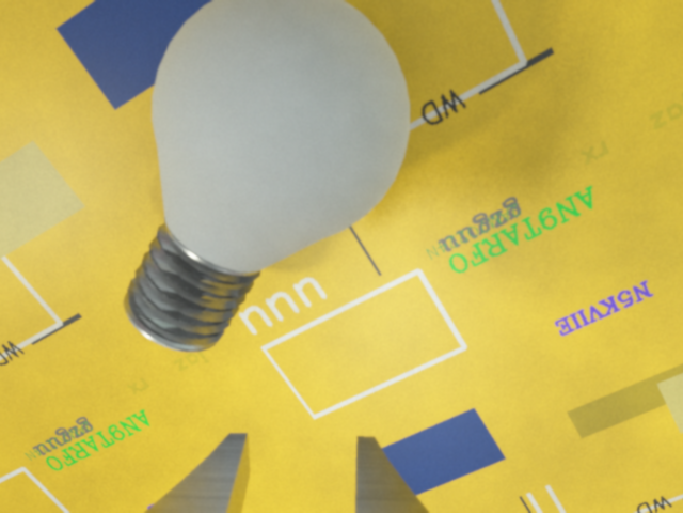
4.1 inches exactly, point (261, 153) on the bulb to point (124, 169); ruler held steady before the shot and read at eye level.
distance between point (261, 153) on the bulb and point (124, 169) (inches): 4.1
